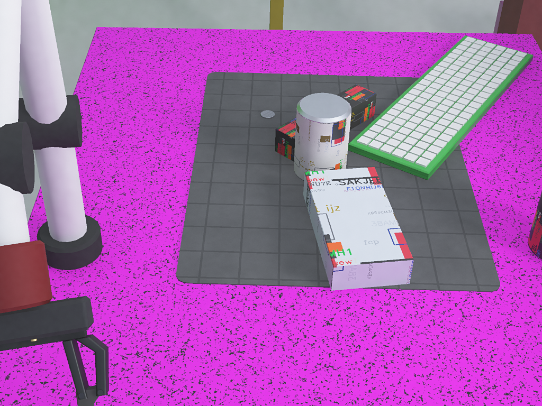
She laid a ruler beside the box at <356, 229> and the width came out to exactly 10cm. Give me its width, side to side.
10cm
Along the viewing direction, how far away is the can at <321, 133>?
About 106.3cm
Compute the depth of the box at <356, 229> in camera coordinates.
About 98.5cm
